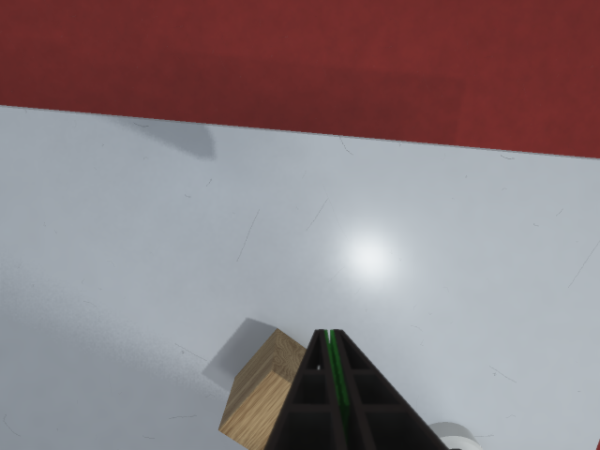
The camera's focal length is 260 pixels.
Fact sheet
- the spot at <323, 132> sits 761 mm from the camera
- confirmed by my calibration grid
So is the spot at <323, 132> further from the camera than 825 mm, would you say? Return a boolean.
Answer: False
